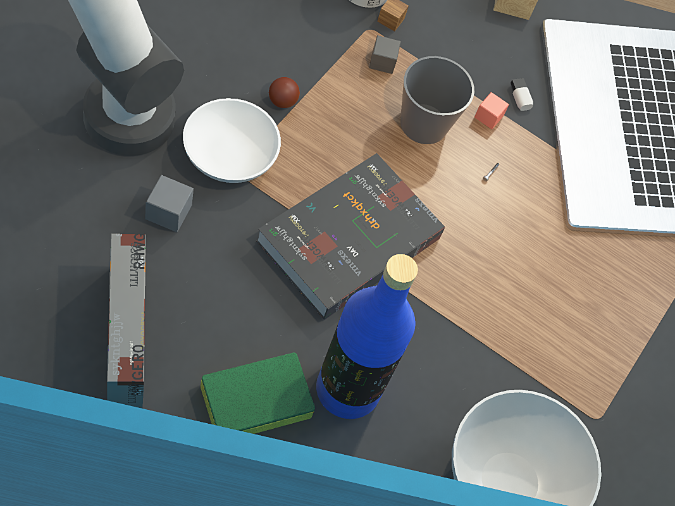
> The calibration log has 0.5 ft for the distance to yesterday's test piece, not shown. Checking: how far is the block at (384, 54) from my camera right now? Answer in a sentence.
The depth of the block at (384, 54) is 5.2 ft.
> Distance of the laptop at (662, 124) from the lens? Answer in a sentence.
The camera is separated from the laptop at (662, 124) by 5.4 ft.
